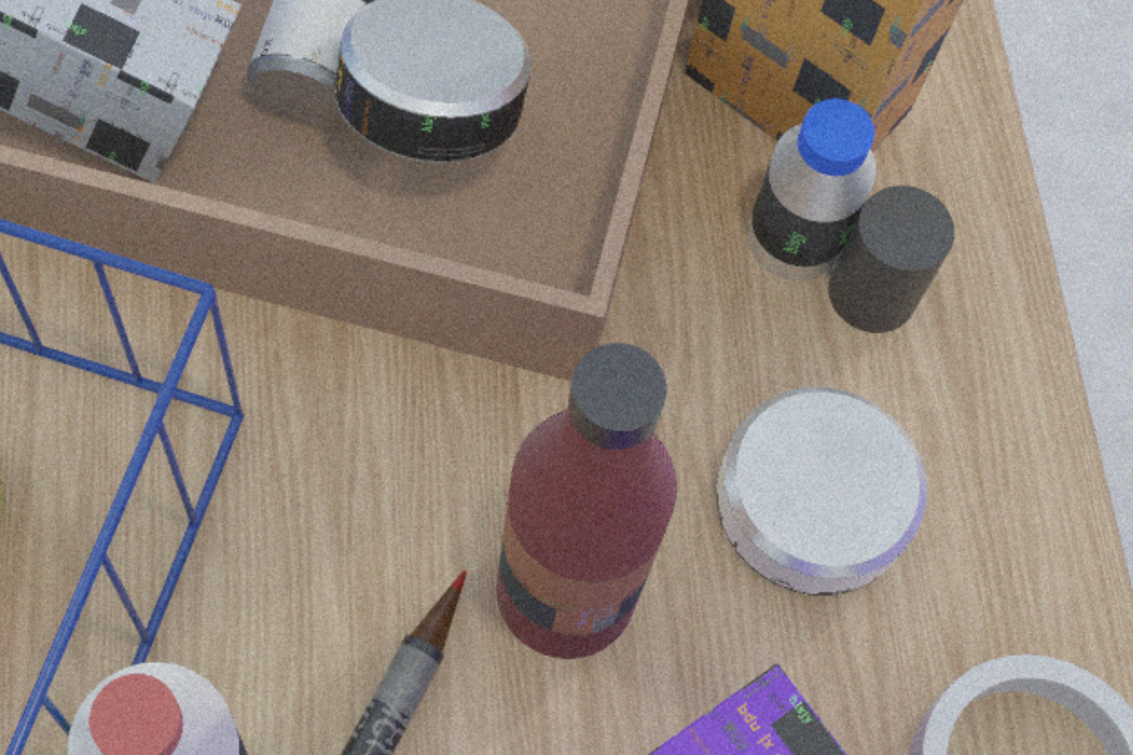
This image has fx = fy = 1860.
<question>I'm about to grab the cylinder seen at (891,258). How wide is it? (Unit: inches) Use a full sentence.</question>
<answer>The cylinder seen at (891,258) has a width of 1.5 inches.</answer>
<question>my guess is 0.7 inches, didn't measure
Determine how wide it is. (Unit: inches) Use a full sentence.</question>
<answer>Width-wise, the cylinder seen at (891,258) comes in at 1.5 inches.</answer>
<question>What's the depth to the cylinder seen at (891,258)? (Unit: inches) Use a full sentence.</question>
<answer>The cylinder seen at (891,258) sits 31.1 inches from the camera.</answer>
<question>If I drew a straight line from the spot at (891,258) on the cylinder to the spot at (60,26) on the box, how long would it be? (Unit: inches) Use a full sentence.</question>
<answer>A straight line from the spot at (891,258) on the cylinder to the spot at (60,26) on the box would be 14.5 inches long.</answer>
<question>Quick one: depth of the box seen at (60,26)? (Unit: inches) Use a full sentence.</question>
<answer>The distance from the camera to the box seen at (60,26) is 31.4 inches.</answer>
